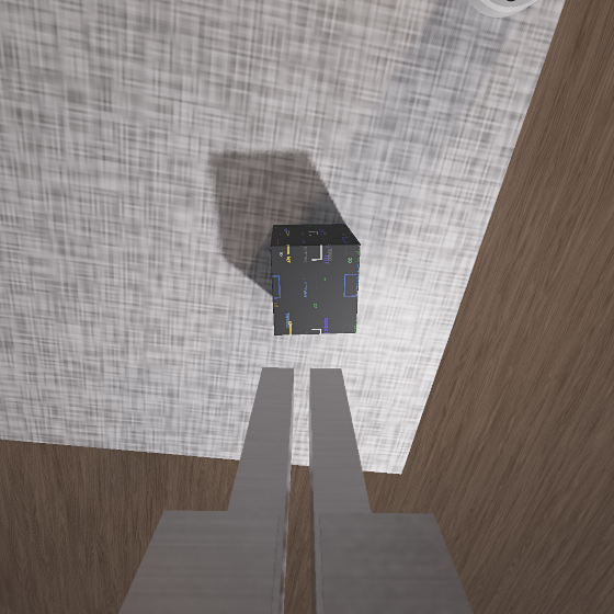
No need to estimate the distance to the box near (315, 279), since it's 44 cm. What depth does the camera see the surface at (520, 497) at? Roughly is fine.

193 cm.

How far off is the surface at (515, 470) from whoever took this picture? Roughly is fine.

186 cm.

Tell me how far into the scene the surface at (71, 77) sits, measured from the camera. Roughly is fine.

45 cm.

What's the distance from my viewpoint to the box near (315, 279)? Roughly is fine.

44 cm.

